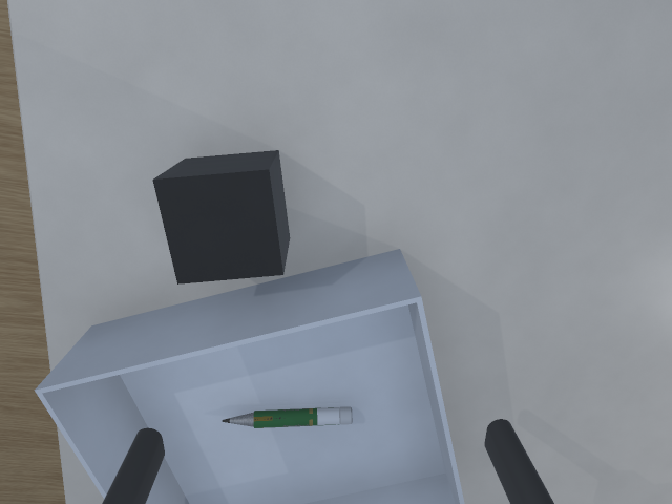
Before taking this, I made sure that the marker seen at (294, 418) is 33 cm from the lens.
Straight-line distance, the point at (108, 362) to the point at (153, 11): 20 cm.
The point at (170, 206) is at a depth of 22 cm.
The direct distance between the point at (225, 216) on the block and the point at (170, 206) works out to 3 cm.
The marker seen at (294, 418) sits 33 cm from the camera.
